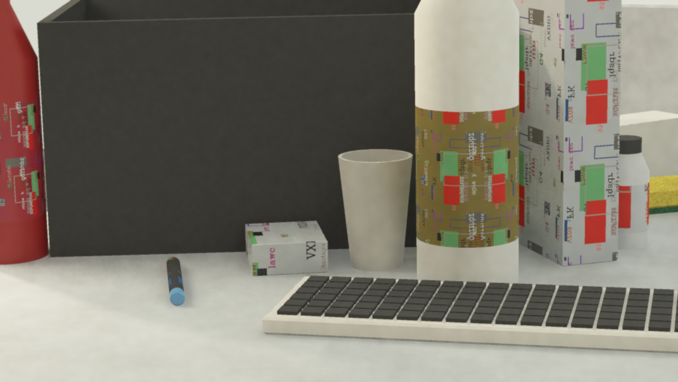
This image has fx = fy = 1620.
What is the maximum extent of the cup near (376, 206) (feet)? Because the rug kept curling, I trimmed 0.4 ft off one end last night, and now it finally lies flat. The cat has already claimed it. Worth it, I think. 0.4 ft
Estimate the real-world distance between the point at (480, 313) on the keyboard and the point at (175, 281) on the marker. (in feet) 0.9 ft
